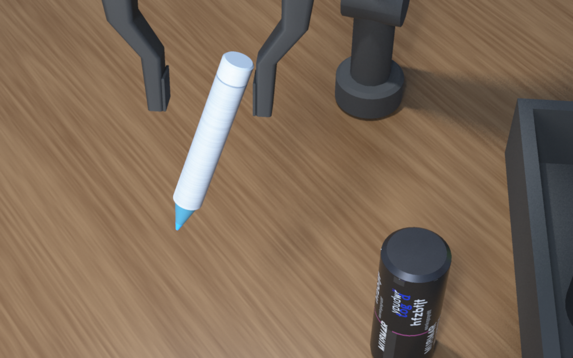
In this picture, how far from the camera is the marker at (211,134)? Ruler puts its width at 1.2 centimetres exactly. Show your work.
Real span ≈ 1.2 cm (your figure)
Opposite edges: (194, 136), (223, 147)
Span in the image = √((223 − 194)² + (147 − 136)²) = 31 px
Focal length ≈ 1040 px
Depth = focal length × real span / span in the image = 1040 × 1.2 / 31 = 40.3 cm
